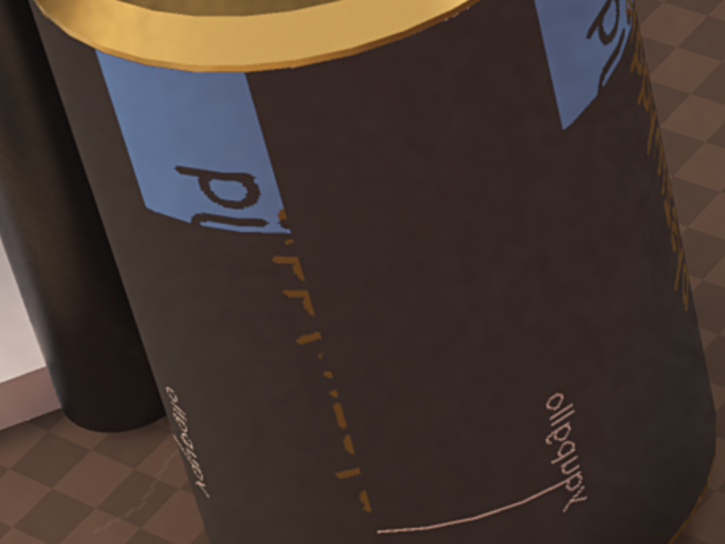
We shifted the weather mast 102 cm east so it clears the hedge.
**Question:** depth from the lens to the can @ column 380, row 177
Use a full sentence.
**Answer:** The depth at the can @ column 380, row 177 is 43.1 cm.

